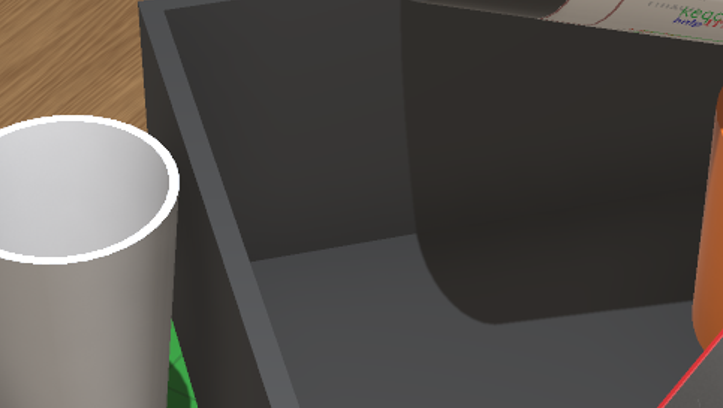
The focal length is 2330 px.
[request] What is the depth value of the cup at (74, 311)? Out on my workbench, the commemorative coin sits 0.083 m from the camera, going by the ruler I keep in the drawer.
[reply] 0.698 m
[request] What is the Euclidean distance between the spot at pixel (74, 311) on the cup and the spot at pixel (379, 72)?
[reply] 0.167 m
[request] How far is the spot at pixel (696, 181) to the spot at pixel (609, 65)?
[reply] 0.074 m
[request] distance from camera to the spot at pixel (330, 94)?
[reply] 0.814 m
